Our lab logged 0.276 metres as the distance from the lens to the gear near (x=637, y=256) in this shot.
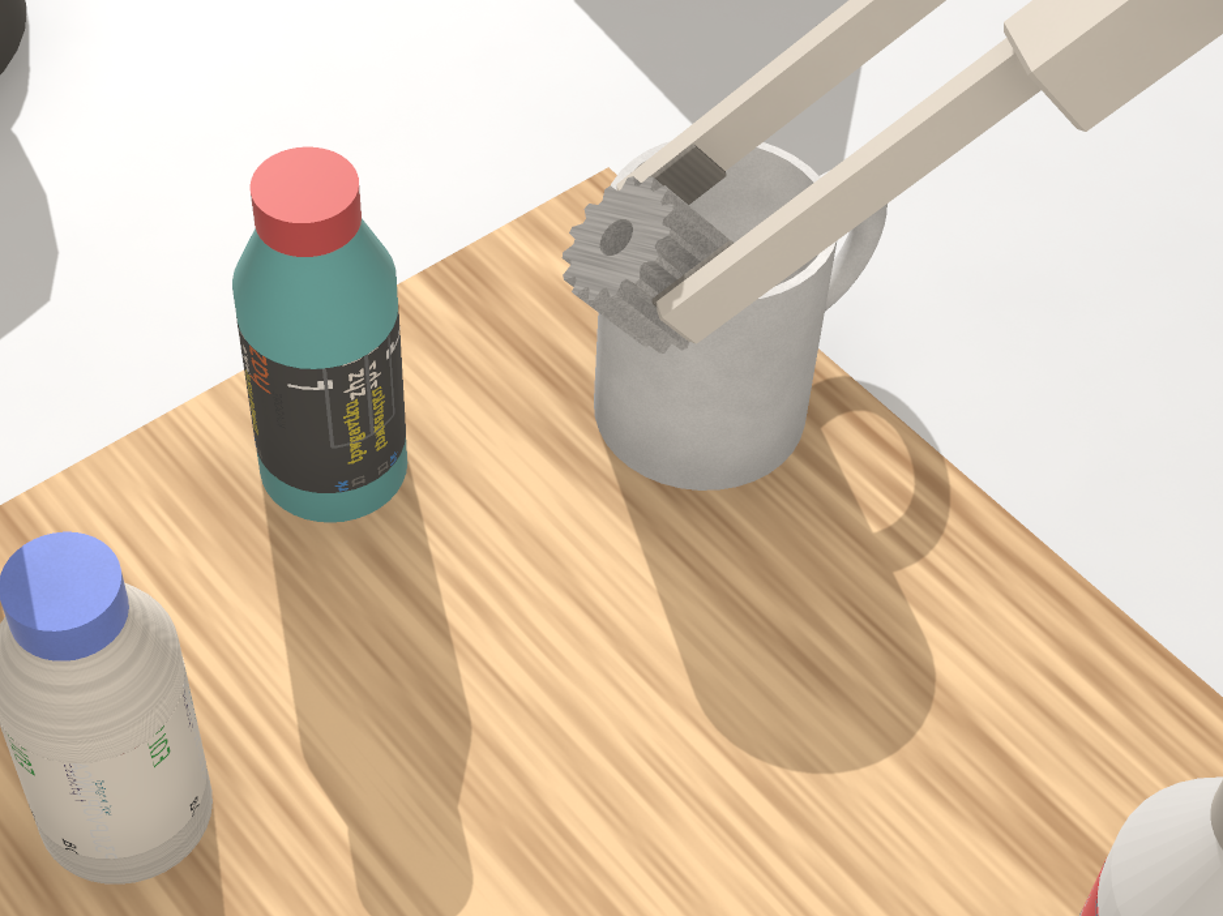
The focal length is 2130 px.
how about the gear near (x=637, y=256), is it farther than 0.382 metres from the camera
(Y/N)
N
